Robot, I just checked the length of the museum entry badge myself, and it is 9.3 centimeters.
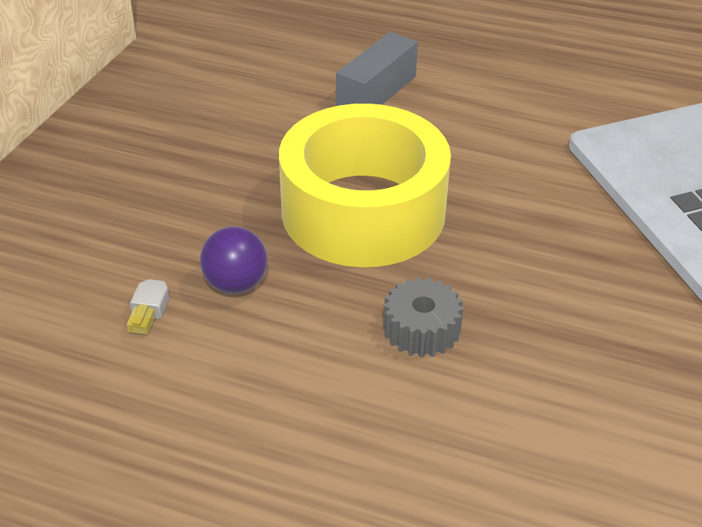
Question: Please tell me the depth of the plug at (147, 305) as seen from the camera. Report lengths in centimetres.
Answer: 59.8

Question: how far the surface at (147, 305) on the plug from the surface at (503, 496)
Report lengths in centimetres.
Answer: 22.8

